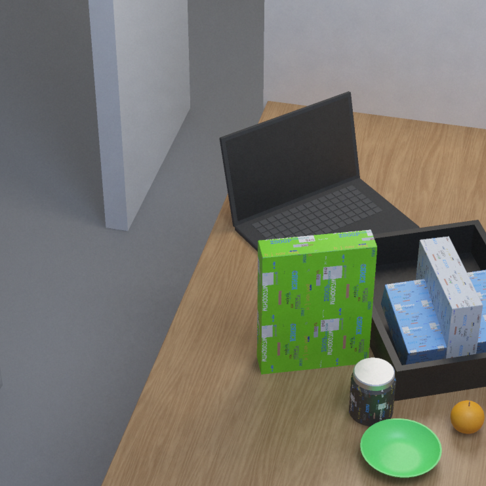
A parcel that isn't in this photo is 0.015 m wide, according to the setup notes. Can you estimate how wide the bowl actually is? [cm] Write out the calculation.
Distance ≈ 250.3 cm
Edge pixels: (361, 443), (441, 453)
Apparent size = √((441 − 361)² + (453 − 443)²) = 81 px
Focal length ≈ 1420 px
Actual size = distance × apparent size / focal length = 250.3 × 81 / 1420 = 14.3 cm
